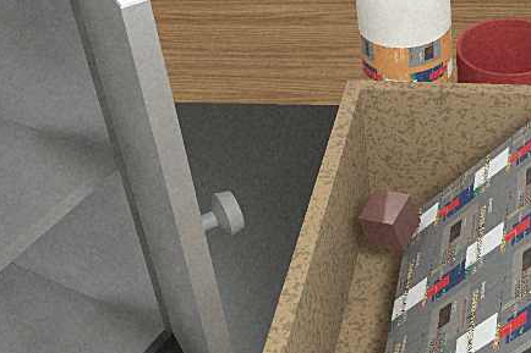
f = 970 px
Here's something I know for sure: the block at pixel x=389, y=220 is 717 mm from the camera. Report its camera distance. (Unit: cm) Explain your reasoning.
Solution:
Distance from the camera = 71.7 cm (your figure)
No estimate is needed, so the answer is 71.7 cm.
